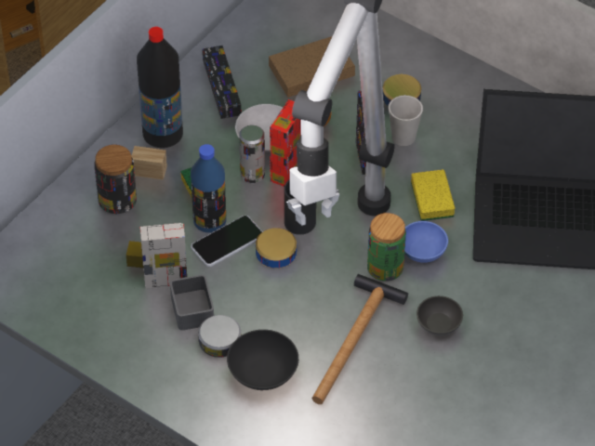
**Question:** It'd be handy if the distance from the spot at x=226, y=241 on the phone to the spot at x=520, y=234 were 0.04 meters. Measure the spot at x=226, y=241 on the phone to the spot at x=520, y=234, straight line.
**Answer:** 0.61 meters

